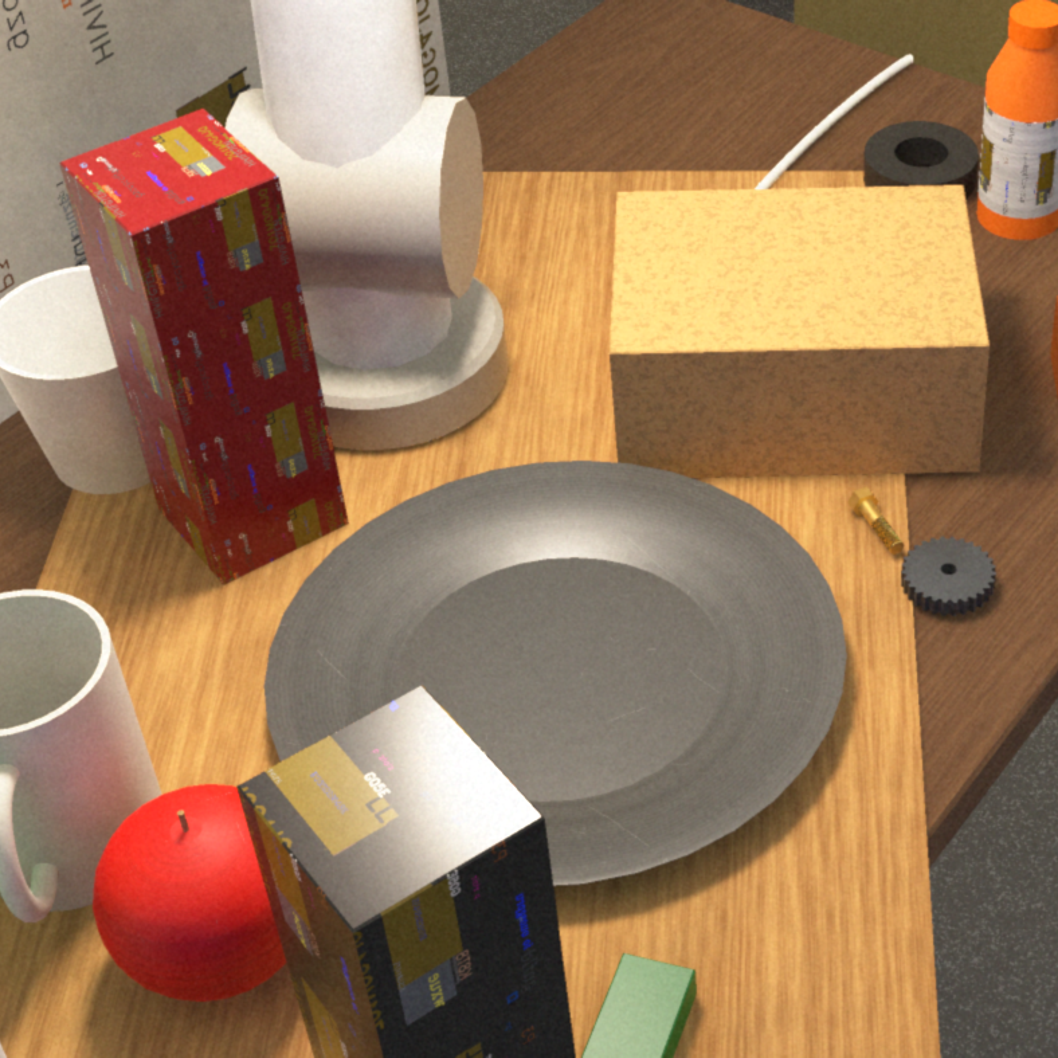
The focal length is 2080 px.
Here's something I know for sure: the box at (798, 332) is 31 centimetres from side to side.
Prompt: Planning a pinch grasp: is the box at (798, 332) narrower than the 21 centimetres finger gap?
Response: No.

